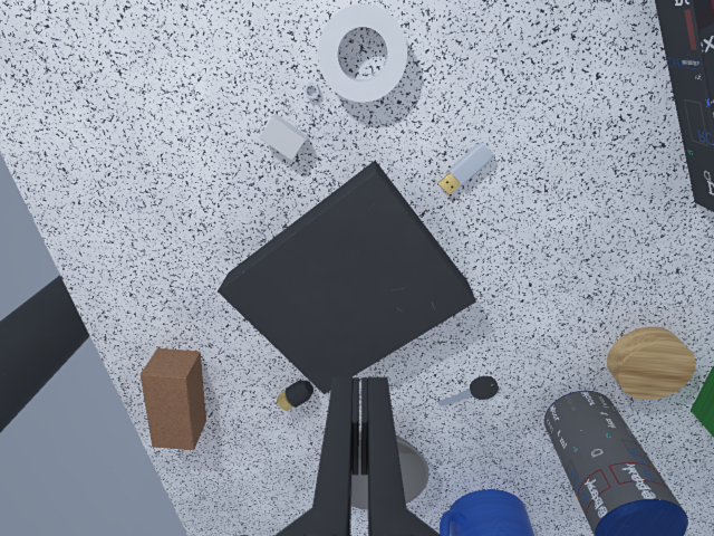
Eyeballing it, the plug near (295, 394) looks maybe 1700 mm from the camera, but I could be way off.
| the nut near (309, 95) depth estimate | 319 mm |
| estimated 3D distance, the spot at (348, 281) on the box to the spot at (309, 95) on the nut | 136 mm |
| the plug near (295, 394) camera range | 421 mm |
